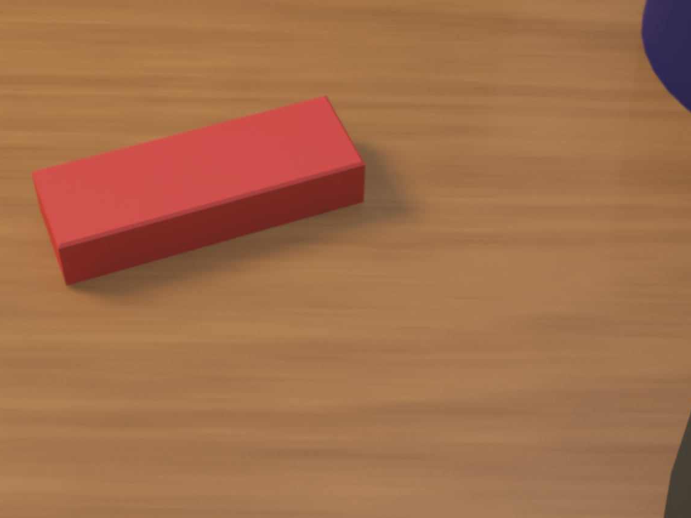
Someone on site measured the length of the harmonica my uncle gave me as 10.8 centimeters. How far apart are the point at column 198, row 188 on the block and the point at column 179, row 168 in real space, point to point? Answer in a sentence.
The straight-line distance between the point at column 198, row 188 on the block and the point at column 179, row 168 is 0.9 centimeters.
